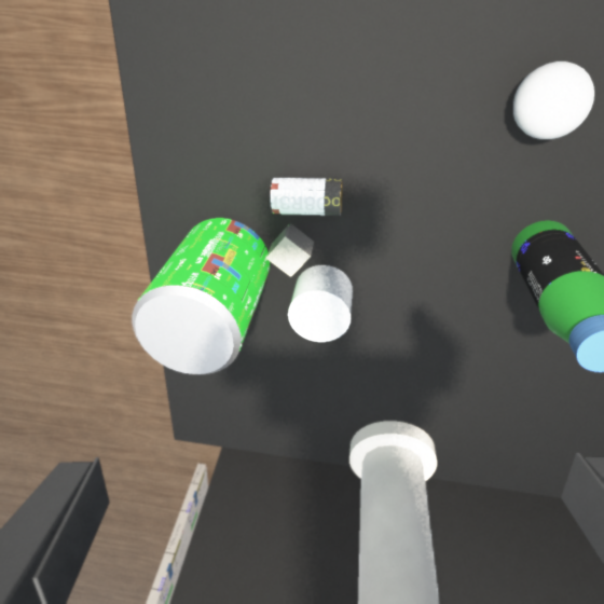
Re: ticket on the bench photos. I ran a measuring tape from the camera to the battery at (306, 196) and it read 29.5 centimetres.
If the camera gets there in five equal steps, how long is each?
5.9 centimetres
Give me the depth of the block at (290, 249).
31.8 centimetres
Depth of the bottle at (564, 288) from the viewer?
24.8 centimetres
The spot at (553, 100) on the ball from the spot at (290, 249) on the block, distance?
17.2 centimetres
